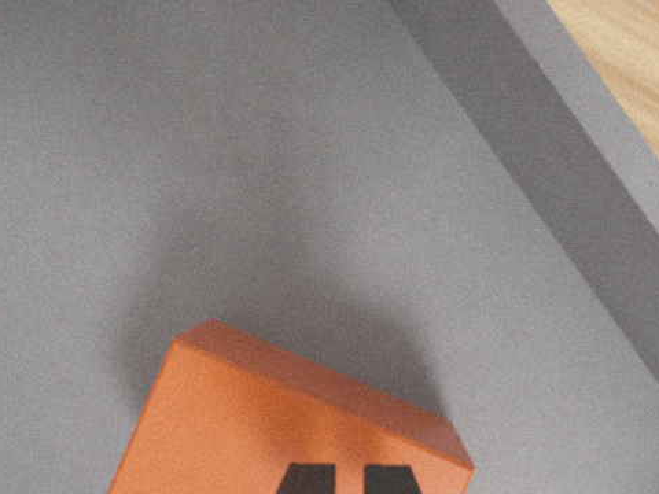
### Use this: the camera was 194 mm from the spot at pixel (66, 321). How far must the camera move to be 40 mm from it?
154 mm.

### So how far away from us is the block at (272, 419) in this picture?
151 mm.

